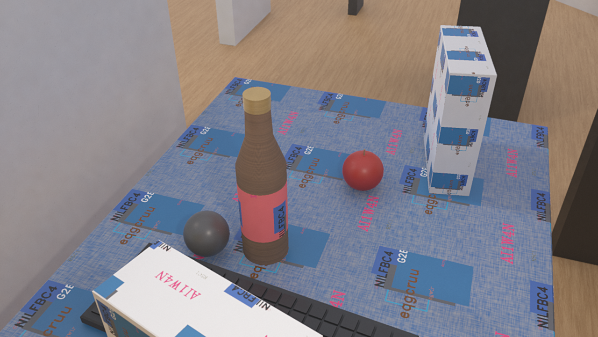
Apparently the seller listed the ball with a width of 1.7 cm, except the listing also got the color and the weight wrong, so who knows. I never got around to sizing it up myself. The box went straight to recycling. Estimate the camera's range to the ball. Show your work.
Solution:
Actual size ≈ 5.7 cm
Edge pixels: (183, 233), (229, 233)
Size in pixels = 229 - 183 = 46 px
Focal length ≈ 550 px
Depth = focal length × actual size / size in pixels = 550 × 5.7 / 46 = 68.2 cm
